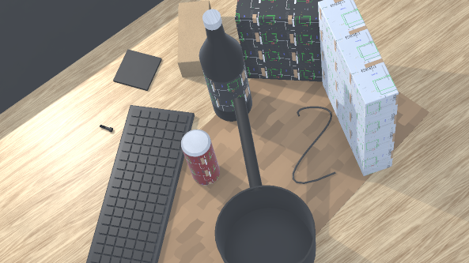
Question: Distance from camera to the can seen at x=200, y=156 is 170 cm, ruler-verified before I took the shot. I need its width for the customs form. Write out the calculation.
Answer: Distance from the camera = 170.0 cm (your figure)
Endpoints: (187, 161), (214, 152)
Span in the image = sqrt((214 - 187)**2 + (161 - 152)**2) = 28 px
Focal length ~ 920 px
Physical span = distance from the camera * span in the image / focal length = 170.0 * 28 / 920 = 5.2 cm
